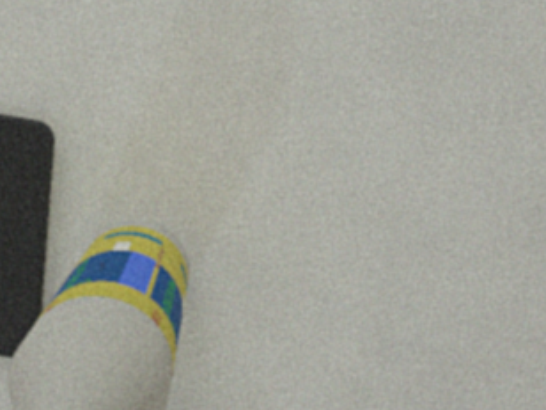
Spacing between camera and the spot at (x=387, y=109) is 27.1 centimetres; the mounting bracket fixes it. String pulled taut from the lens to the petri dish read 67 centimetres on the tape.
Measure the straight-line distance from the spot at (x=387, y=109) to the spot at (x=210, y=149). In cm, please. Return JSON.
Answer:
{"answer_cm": 8.1}
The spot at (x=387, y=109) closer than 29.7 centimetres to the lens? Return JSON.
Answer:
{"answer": true}
